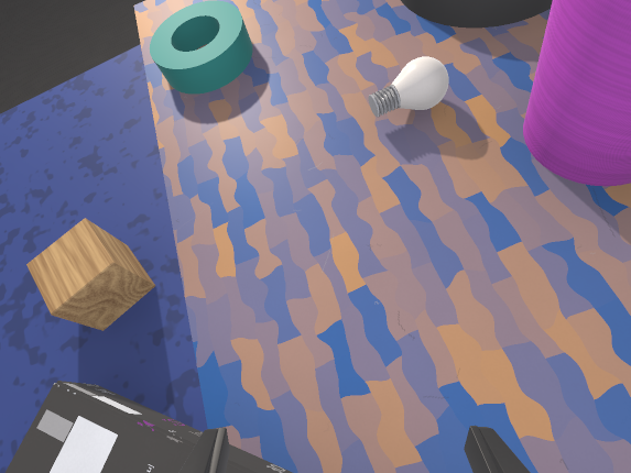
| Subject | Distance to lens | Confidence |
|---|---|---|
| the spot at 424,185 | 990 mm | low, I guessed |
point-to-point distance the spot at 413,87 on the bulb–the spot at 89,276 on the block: 166 mm
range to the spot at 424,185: 177 mm
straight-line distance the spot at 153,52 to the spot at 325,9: 113 mm
